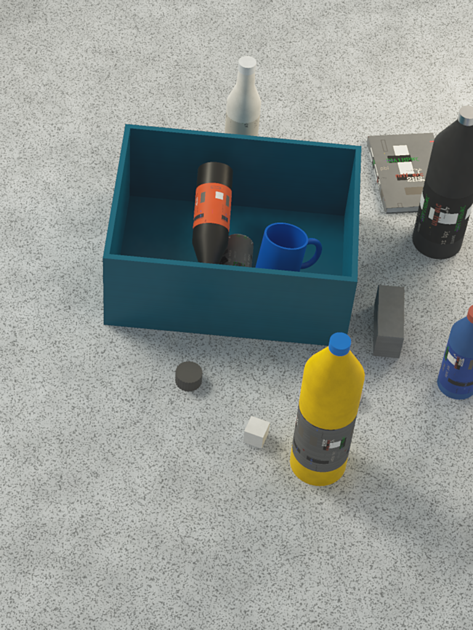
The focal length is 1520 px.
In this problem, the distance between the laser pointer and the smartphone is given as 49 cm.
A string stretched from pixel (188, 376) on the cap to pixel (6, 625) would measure 50 cm.
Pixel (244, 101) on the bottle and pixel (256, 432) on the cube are 61 cm apart.
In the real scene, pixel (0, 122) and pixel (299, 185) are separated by 58 cm, point to point.
